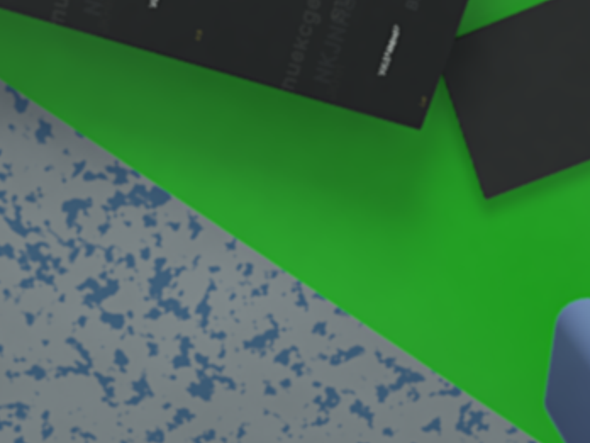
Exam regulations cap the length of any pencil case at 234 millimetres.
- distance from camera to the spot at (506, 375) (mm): 301
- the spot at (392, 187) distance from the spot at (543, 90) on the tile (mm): 56
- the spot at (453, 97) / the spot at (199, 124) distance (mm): 81
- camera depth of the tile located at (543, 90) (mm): 262
